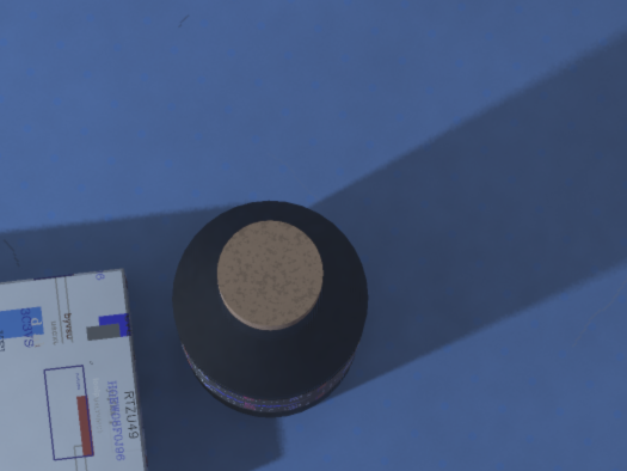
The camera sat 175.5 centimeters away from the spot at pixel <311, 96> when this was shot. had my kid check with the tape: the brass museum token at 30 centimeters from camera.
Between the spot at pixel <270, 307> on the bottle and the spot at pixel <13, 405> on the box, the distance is 27.4 centimeters.
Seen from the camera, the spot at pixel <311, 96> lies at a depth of 175.5 centimeters.
